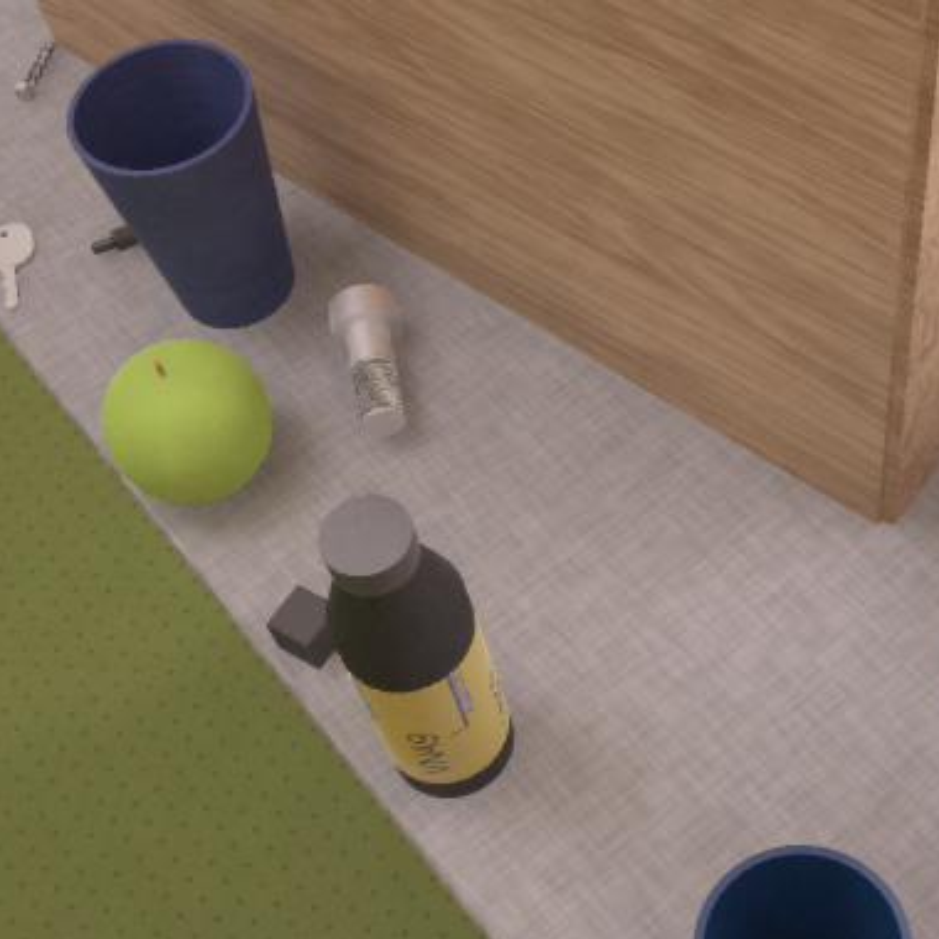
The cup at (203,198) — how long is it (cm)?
12.2 centimetres

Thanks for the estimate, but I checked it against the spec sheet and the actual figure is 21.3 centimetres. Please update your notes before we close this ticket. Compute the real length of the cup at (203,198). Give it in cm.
21.3 centimetres

